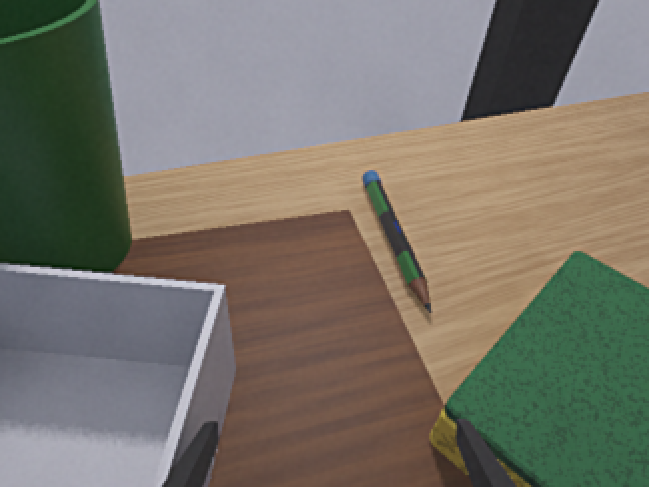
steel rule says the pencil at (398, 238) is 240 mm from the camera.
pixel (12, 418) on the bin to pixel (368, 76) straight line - 2612 mm.
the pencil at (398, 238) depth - 240 mm.
